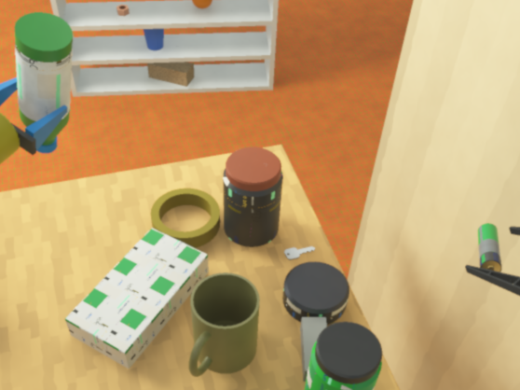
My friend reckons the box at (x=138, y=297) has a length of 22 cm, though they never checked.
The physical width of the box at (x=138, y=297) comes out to 9.7 cm.
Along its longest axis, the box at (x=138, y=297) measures 18.2 cm.
